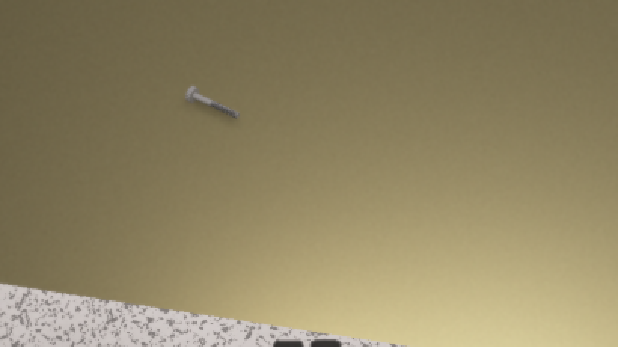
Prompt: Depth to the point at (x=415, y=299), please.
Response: Roughly 194 mm from the viewpoint.

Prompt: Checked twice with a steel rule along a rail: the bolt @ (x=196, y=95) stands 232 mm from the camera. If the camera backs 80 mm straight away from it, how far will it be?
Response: It works out to 312 mm.

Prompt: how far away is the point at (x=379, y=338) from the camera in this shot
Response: 188 mm from the camera.

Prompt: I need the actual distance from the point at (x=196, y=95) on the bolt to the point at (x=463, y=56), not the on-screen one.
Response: Straight line: 119 mm.

